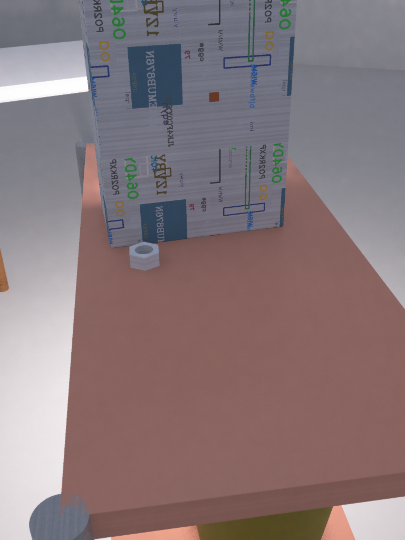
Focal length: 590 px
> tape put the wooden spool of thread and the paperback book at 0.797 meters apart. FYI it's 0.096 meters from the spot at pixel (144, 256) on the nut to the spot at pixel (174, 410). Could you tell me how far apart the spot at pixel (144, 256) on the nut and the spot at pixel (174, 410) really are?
0.096 meters.
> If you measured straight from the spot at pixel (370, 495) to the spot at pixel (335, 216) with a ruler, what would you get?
1.345 meters.
